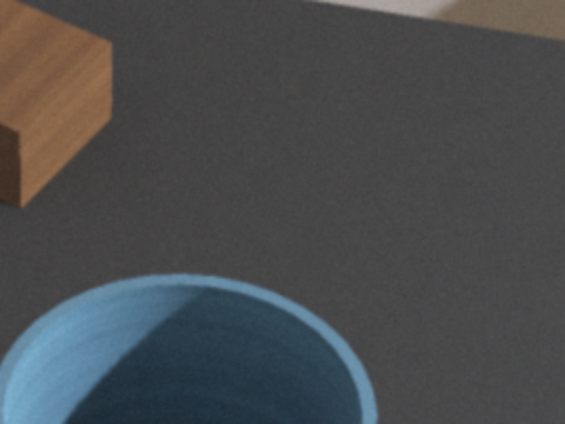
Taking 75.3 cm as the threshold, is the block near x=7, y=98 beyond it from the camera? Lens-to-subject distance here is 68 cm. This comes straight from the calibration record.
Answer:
Nope
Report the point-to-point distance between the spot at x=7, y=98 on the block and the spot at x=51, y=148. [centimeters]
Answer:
1.7
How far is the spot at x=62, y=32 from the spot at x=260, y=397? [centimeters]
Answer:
15.6
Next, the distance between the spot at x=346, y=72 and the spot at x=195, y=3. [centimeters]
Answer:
4.4
